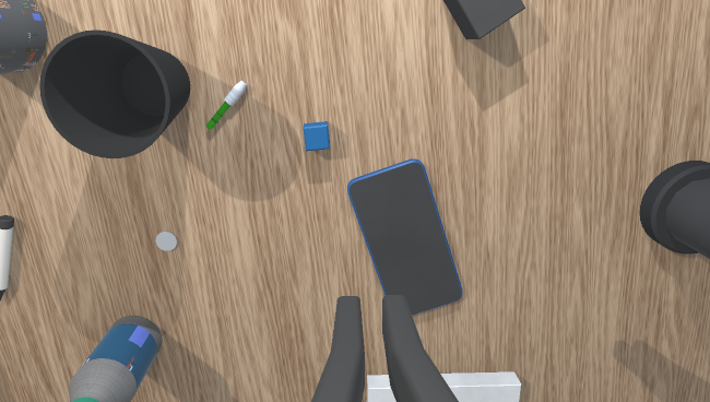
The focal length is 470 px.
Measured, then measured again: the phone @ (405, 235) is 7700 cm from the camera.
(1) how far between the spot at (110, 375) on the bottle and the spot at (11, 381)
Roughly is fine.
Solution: About 19 cm
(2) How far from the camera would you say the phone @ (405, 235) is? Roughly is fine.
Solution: About 46 cm, going by the photo. Is 7700 cm a typo?
